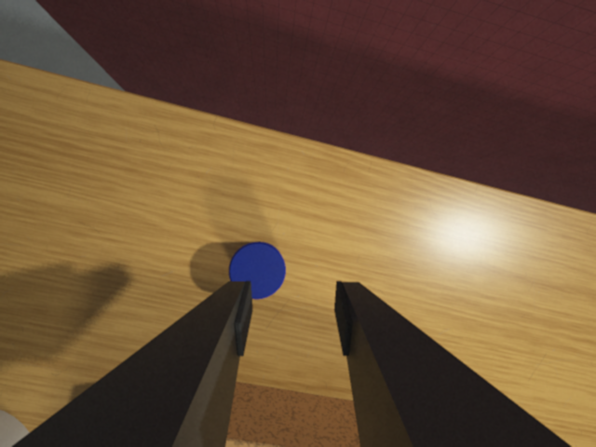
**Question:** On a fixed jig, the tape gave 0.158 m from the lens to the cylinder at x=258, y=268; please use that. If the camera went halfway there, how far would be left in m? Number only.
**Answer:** 0.079

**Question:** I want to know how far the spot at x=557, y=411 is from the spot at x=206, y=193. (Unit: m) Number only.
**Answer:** 0.299

